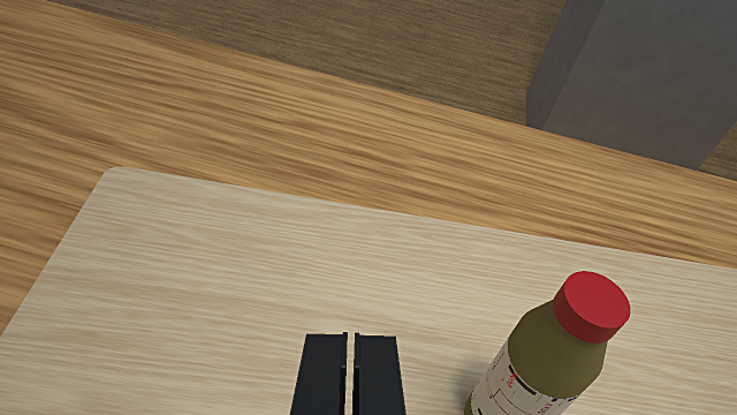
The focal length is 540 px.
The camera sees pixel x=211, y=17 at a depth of 75.8 inches.
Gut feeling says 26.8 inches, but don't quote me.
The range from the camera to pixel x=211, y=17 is 75.8 inches.
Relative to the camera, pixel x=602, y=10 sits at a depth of 50 inches.
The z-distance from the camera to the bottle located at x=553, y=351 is 9.8 inches.
